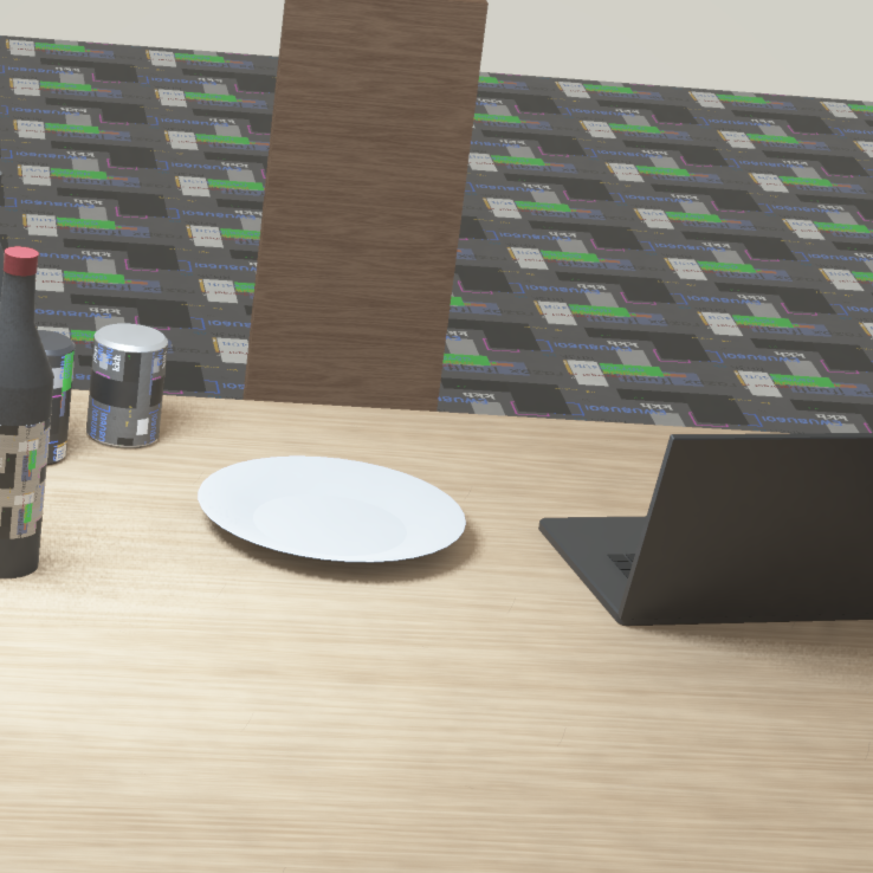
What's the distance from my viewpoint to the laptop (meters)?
3.2 m
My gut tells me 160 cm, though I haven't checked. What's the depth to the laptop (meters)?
3.2 m
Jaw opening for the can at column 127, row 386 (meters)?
0.07 m
